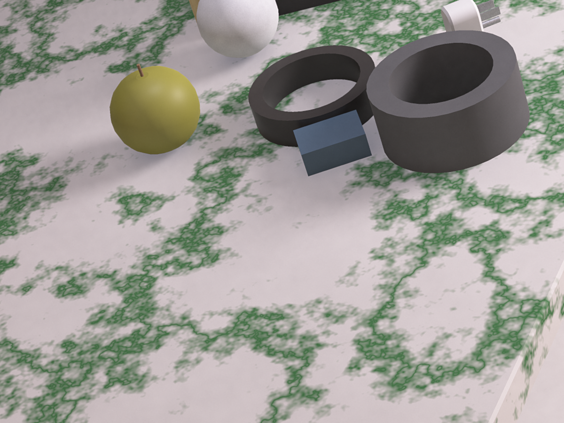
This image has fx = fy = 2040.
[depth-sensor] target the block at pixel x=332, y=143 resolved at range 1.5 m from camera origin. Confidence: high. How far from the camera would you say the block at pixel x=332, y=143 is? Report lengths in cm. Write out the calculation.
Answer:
Depth: about 150.0 cm, as given
There's nothing to calculate: the depth is 150.0 cm.
